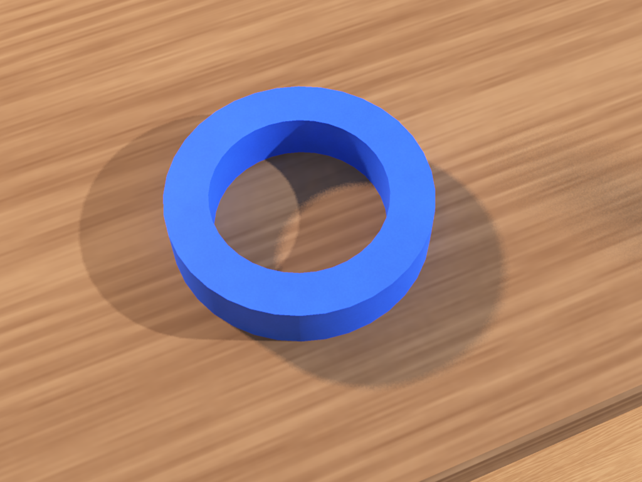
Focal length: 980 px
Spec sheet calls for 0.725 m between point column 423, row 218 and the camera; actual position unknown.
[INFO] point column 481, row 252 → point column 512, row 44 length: 0.12 m.
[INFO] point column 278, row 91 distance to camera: 0.435 m.
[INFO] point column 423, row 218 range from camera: 0.401 m.
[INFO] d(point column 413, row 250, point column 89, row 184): 0.151 m.
